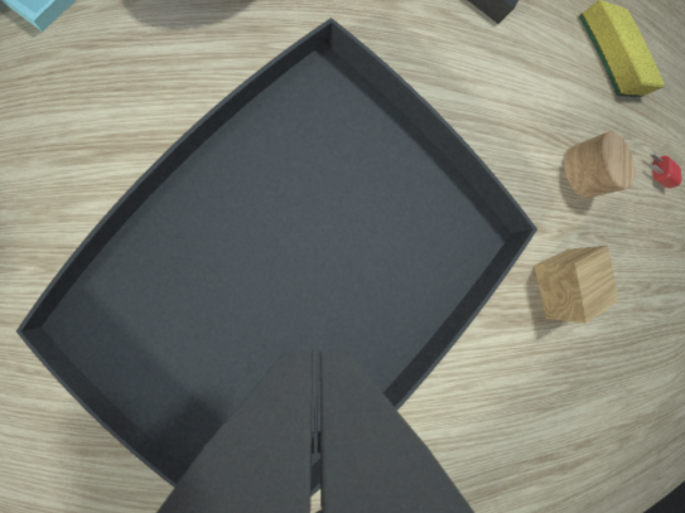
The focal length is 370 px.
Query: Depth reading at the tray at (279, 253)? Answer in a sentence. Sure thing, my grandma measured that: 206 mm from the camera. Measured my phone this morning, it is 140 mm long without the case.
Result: The distance between the lens and the tray at (279, 253) is 206 mm.
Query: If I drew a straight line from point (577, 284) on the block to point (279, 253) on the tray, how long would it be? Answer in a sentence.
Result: Going straight from point (577, 284) on the block to point (279, 253) on the tray covers 190 mm.
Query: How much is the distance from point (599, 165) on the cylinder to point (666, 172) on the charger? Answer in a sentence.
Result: Measured in 3D, the distance from point (599, 165) on the cylinder to point (666, 172) on the charger is 159 mm.
